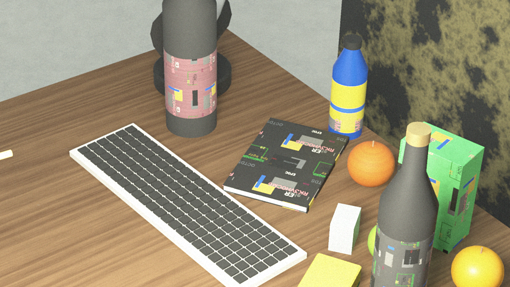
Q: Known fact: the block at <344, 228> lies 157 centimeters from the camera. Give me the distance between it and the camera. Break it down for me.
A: Depth = 157.0 cm (as stated)
No estimate is needed, so the answer is 157.0 cm.
